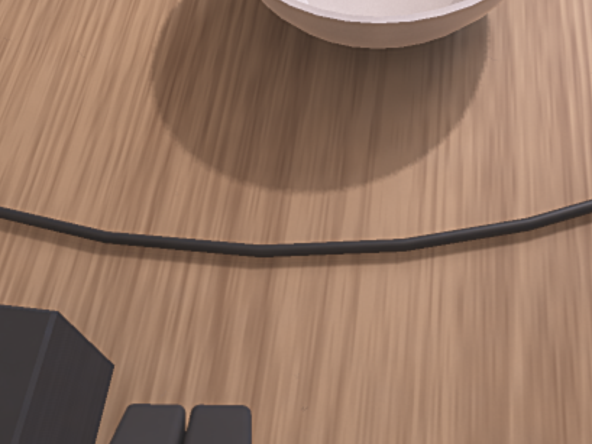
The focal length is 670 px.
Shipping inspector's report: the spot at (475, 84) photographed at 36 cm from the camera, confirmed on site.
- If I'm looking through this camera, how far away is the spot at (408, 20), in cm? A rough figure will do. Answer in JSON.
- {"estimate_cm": 31}
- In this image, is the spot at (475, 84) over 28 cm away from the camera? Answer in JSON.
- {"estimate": true}
